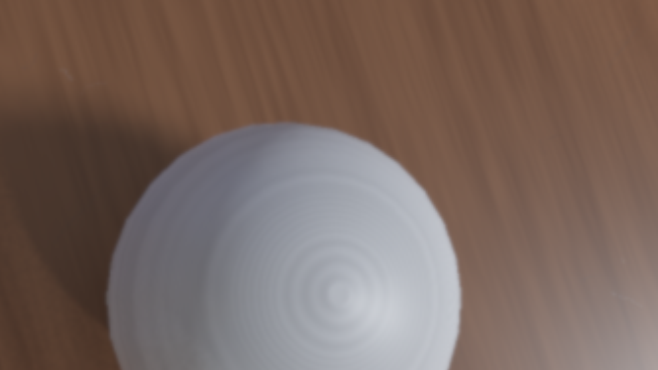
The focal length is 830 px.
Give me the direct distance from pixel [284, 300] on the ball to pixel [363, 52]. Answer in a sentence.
A string stretched from pixel [284, 300] on the ball to pixel [363, 52] would measure 9.8 cm.

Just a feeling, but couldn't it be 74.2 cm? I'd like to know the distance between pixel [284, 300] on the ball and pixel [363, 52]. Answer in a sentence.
From pixel [284, 300] on the ball to pixel [363, 52] it is 9.8 cm.

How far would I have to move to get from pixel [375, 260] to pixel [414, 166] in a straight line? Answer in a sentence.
Measured in 3D, the distance from pixel [375, 260] to pixel [414, 166] is 8 cm.

